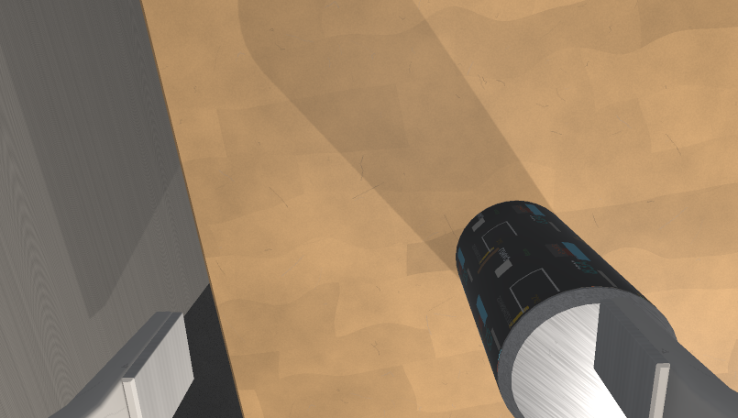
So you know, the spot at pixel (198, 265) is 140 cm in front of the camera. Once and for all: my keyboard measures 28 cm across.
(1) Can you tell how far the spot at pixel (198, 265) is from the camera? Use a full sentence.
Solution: The distance from the camera to the spot at pixel (198, 265) is 140 cm.
